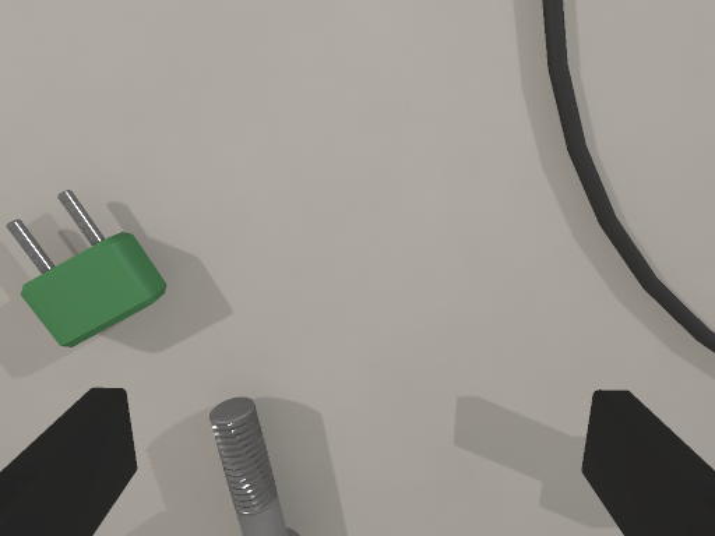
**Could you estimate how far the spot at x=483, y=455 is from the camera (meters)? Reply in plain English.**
It's about 0.183 meters away.

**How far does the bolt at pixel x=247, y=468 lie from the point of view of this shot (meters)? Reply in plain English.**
Estimated at 0.159 meters.

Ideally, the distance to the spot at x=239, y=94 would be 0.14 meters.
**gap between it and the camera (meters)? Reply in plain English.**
Depth: 0.145 meters.

